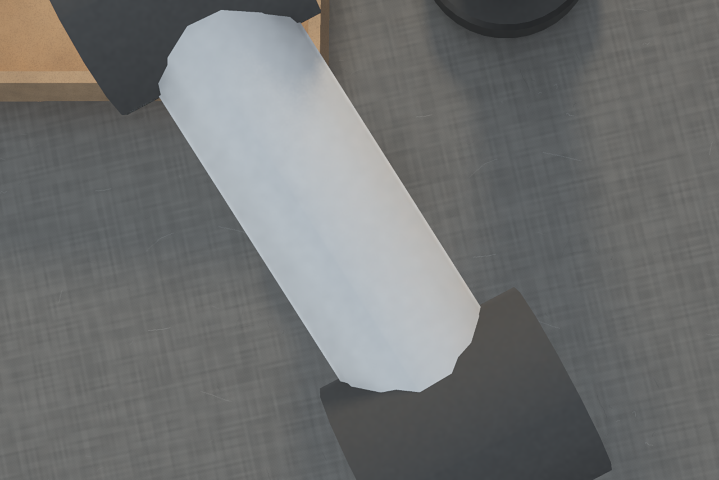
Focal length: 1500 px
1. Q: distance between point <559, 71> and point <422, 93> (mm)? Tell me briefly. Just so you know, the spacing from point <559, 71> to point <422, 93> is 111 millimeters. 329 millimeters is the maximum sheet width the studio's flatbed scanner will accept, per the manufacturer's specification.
I get 111 millimeters.
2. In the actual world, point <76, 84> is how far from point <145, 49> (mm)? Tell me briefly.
It comes to 584 millimeters.
